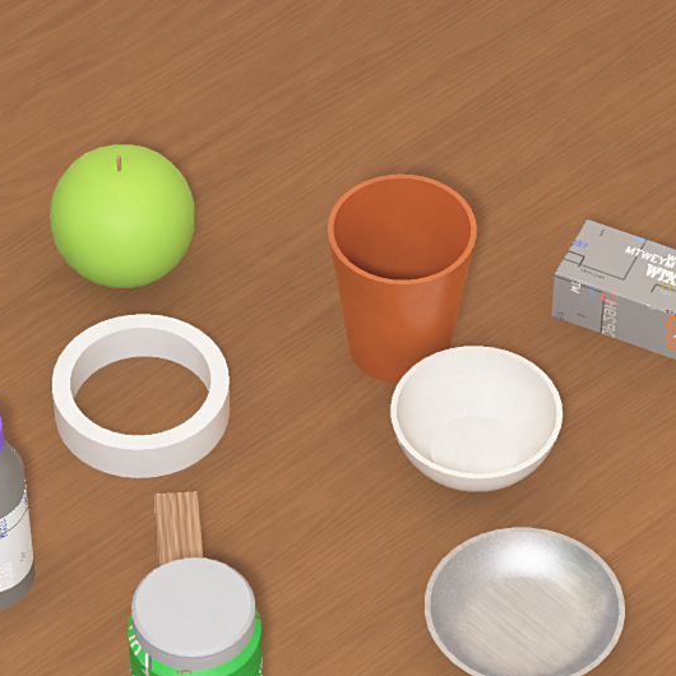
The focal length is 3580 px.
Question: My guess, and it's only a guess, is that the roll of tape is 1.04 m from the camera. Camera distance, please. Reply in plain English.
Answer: It's about 1.96 m away.

